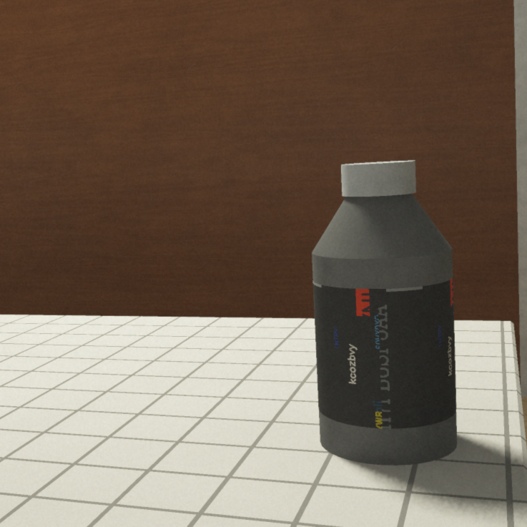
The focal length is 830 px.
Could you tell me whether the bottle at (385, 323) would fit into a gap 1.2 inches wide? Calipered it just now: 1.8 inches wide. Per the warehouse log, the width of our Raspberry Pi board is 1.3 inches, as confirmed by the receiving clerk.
No

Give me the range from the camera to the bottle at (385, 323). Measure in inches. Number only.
10.6

